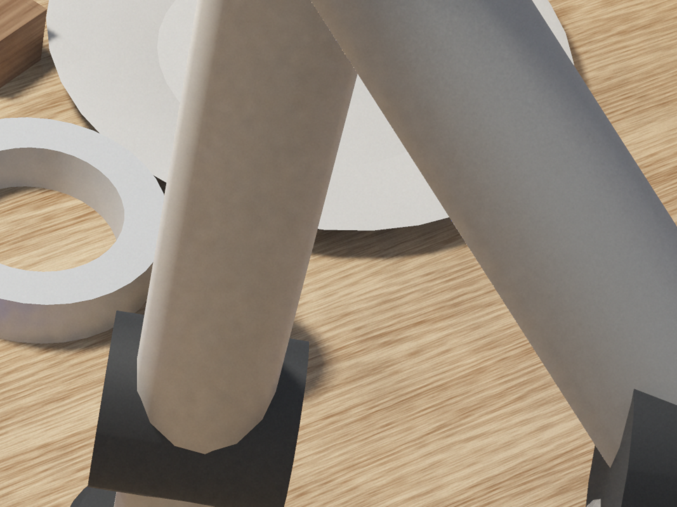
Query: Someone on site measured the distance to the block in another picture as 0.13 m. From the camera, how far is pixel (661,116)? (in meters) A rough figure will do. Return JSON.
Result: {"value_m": 1.54}
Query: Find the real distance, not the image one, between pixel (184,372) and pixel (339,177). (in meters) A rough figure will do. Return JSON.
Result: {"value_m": 0.35}
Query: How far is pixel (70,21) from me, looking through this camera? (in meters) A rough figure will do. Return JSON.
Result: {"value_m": 1.5}
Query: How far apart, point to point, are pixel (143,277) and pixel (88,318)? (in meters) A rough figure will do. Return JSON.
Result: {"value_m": 0.03}
